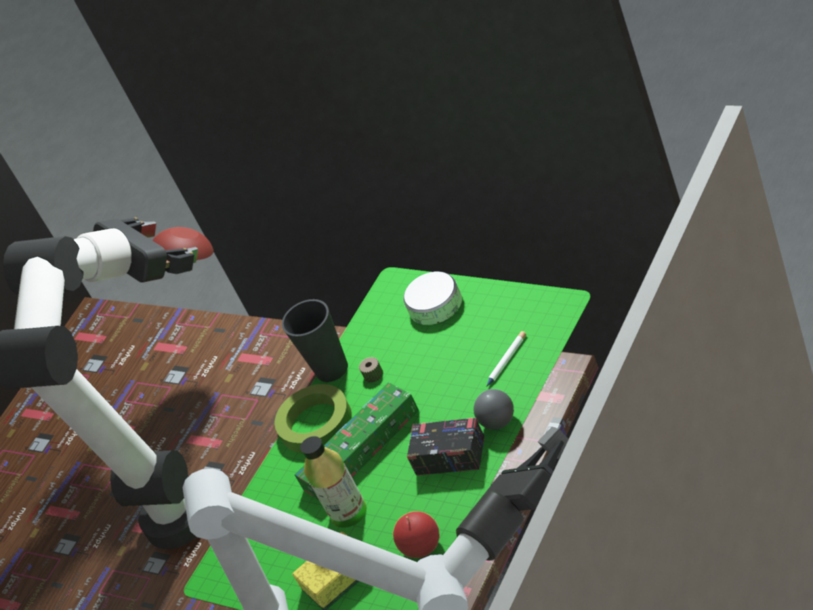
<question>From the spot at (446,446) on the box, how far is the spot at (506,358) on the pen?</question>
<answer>Roughly 0.6 ft</answer>
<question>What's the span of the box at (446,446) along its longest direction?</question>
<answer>Roughly 0.3 ft</answer>
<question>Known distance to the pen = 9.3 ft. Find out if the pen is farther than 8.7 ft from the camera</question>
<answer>Yep</answer>
